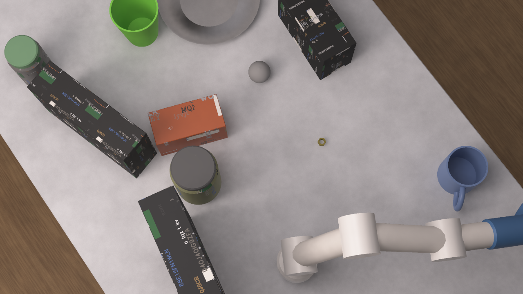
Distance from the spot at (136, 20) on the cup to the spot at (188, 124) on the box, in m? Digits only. 0.26
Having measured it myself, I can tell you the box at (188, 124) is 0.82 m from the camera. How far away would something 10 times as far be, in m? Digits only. 8.2
